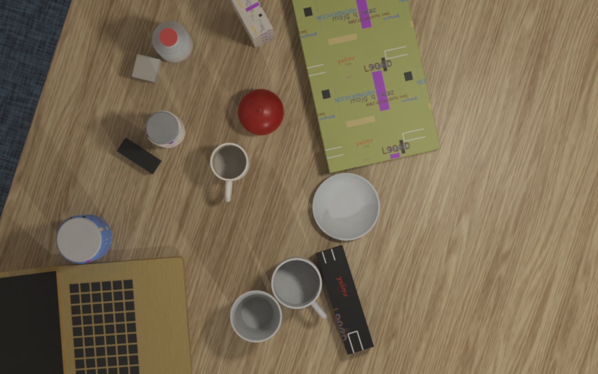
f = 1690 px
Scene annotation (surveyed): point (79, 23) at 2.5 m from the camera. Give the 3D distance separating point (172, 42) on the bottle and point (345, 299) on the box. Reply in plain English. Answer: Straight line: 0.45 m.
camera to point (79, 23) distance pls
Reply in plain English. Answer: No need to estimate: it's 2.5 m.
